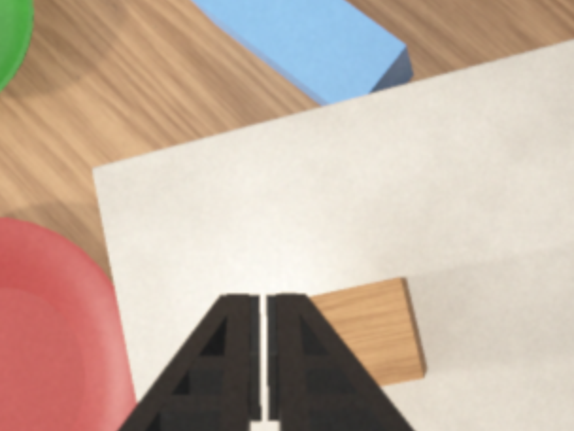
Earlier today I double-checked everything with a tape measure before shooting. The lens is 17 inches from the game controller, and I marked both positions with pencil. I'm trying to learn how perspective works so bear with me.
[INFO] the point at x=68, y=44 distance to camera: 19 inches
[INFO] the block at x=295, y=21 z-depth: 15 inches
